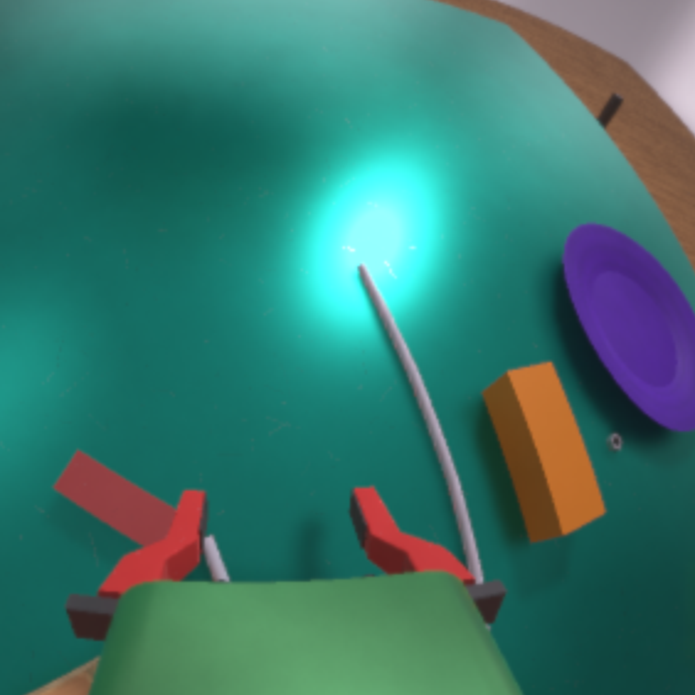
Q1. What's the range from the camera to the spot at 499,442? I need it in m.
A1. 0.239

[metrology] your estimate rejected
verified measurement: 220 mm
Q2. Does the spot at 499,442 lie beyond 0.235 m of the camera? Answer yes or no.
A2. no

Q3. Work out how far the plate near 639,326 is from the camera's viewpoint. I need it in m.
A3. 0.299

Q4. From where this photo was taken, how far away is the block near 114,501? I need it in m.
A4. 0.147

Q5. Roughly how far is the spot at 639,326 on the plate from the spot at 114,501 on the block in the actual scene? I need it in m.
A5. 0.348

